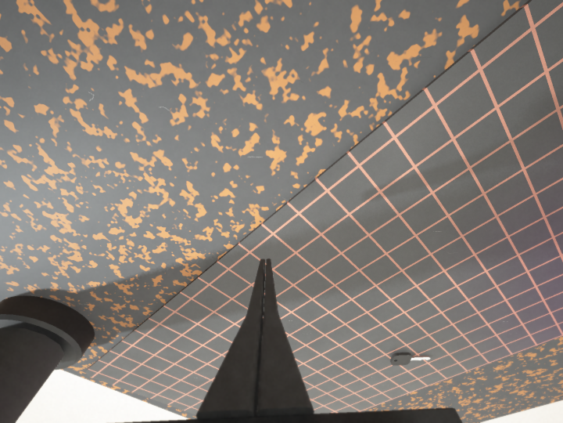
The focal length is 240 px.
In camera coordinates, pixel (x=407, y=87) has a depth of 139mm.
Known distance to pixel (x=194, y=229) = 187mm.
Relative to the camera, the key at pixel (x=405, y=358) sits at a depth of 278mm.
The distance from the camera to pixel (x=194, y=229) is 187mm.
